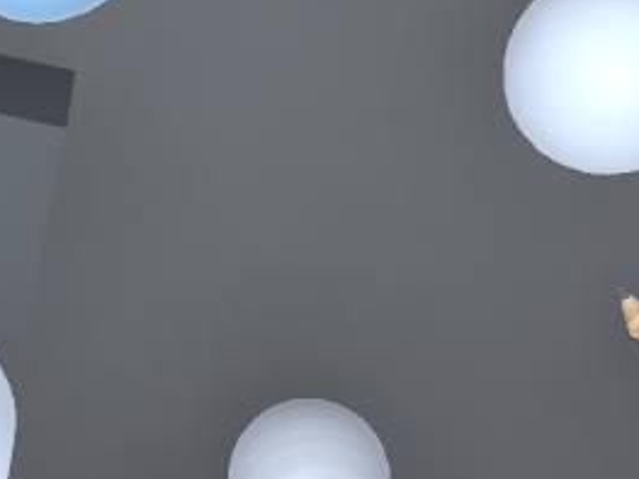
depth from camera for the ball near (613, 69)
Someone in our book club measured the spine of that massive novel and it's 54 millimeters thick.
About 230 millimeters
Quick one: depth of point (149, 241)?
About 277 millimeters
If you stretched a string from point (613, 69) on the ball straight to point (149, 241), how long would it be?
About 112 millimeters
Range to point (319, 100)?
About 267 millimeters
